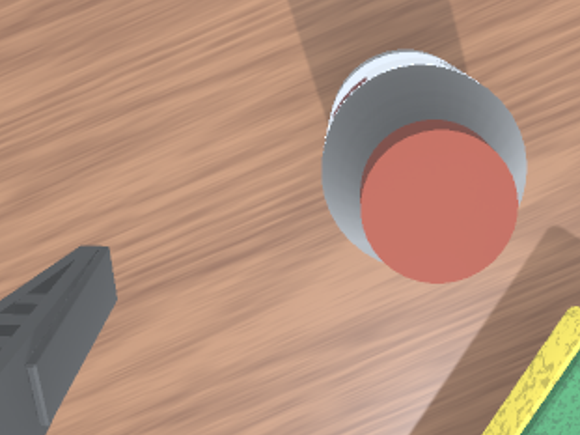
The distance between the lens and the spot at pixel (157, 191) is 10 inches.
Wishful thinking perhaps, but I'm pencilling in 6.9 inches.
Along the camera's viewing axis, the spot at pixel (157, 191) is 10 inches out.
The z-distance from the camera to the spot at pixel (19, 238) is 10.4 inches.
